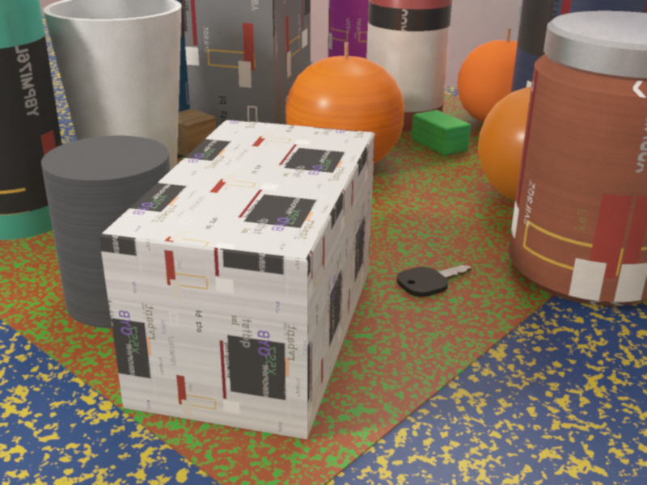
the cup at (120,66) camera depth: 41.3 cm
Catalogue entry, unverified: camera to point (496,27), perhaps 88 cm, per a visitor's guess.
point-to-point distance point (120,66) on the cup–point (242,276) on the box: 20.9 cm
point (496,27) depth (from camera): 355.1 cm
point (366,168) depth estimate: 34.2 cm
